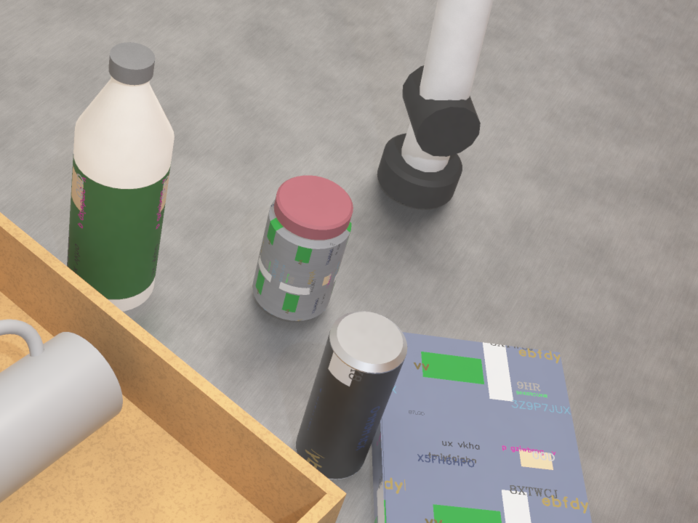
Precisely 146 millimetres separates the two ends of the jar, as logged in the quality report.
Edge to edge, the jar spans 77 millimetres.
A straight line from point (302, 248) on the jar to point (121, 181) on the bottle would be 181 millimetres long.
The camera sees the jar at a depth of 1056 millimetres.
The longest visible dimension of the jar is 146 millimetres.
